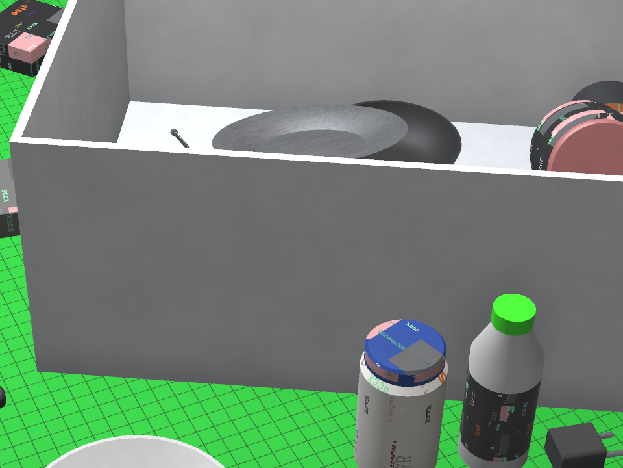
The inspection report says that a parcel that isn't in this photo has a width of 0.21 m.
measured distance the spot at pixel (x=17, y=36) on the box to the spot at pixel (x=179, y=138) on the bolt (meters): 0.228
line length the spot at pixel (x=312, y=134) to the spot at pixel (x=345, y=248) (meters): 0.272
